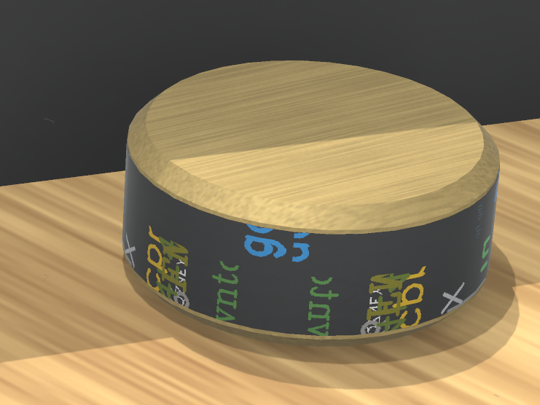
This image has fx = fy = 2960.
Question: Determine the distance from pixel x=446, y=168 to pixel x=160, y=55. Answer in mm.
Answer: around 92 mm

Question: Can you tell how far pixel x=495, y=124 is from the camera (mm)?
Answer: around 767 mm

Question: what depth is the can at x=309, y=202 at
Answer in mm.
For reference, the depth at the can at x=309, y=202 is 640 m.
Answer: It looks closer to 640 mm, so I'd double-check that 640 m.

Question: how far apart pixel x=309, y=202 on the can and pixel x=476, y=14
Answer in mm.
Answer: around 127 mm

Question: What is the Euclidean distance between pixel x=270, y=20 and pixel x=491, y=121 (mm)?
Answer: around 74 mm

